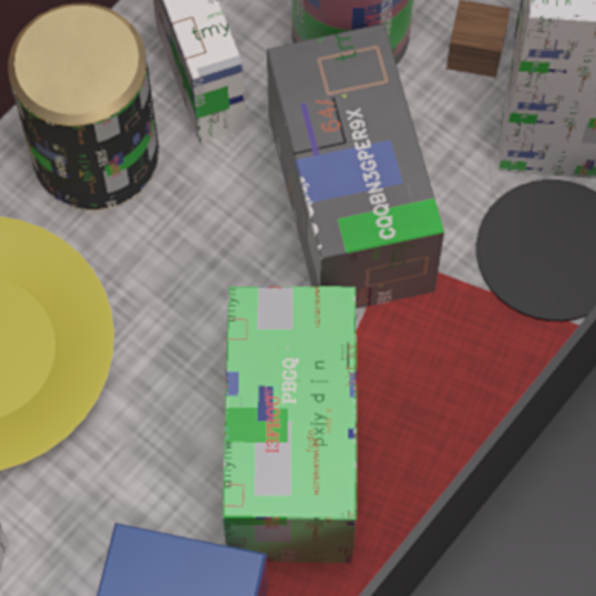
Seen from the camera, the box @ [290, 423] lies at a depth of 99 cm.
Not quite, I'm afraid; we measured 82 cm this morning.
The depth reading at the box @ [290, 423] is 82 cm.
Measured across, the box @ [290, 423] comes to 5 cm.
